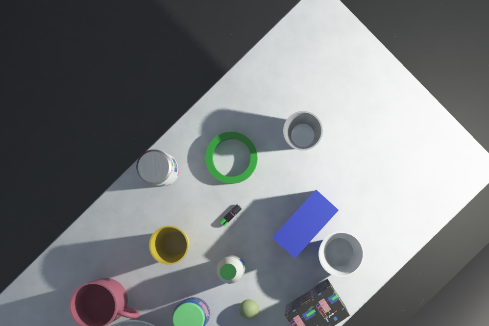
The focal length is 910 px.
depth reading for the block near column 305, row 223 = 5.7 feet.
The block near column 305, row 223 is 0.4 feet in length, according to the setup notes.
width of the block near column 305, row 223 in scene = 0.2 feet.
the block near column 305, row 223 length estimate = 0.4 feet.
